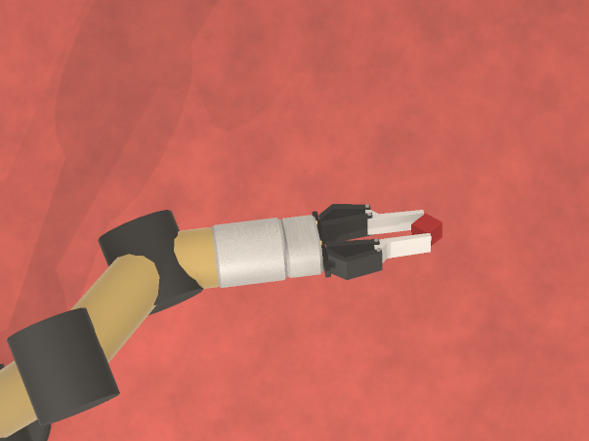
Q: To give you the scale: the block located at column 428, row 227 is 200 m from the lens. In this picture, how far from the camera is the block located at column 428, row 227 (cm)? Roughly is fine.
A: It looks closer to 199 centimeters, so I'd double-check that 200 m.
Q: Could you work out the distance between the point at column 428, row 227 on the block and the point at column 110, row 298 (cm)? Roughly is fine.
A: Roughly 36 centimeters.
